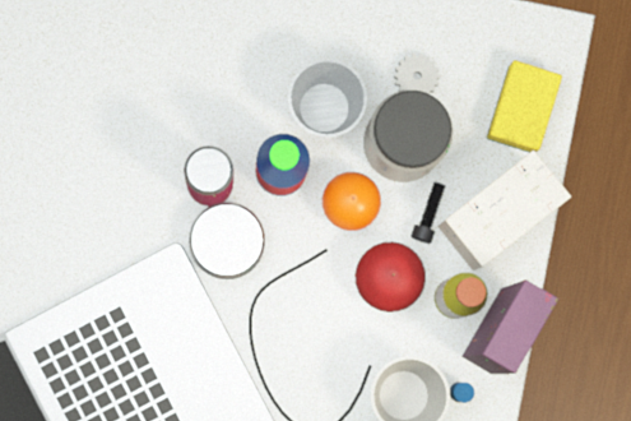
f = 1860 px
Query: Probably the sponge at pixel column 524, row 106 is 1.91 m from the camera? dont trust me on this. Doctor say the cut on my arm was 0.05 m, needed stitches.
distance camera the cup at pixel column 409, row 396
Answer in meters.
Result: approx. 2.08 m
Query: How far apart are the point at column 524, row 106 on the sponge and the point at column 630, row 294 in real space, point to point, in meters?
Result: approx. 0.91 m
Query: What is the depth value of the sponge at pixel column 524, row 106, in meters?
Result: approx. 2.08 m
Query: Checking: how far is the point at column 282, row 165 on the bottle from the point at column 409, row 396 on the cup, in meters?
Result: approx. 0.32 m
